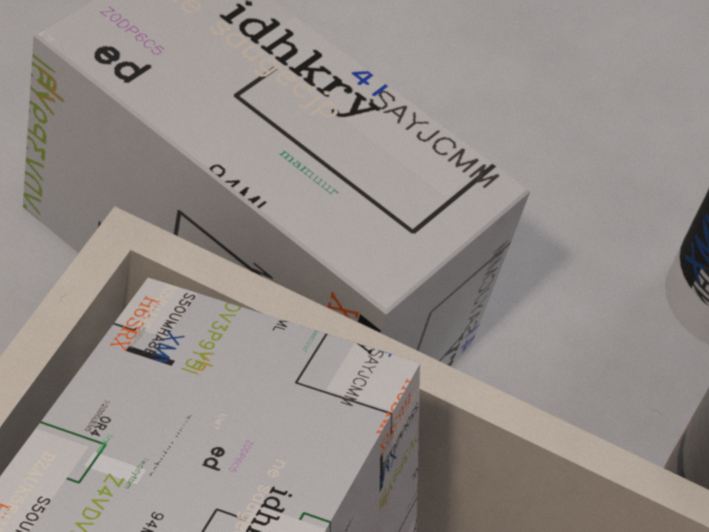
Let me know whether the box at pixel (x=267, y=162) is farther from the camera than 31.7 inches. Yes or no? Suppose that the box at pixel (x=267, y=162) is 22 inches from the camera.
No

